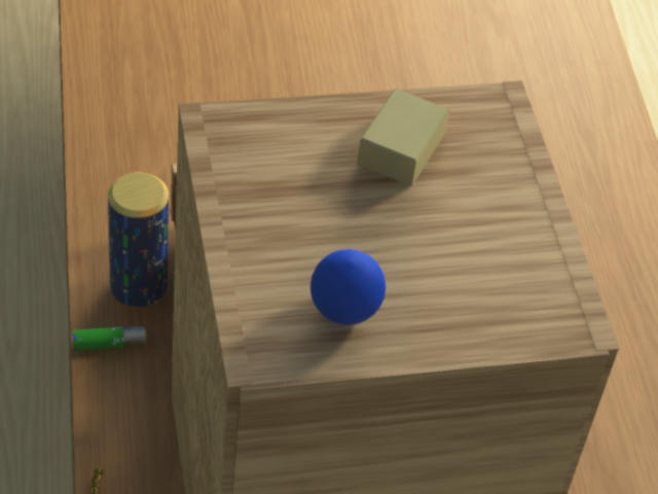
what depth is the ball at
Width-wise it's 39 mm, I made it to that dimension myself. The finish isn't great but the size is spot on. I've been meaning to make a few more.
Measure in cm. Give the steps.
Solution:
Real size ≈ 3.9 cm (from the question)
Edges: (321, 260), (374, 313)
Size in the image = √((374 - 321)² + (313 - 260)²) = 75 px
Focal length ≈ 1690 px
Depth = focal length · real size / size in the image = 1690 · 3.9 / 75 = 87.9 cm
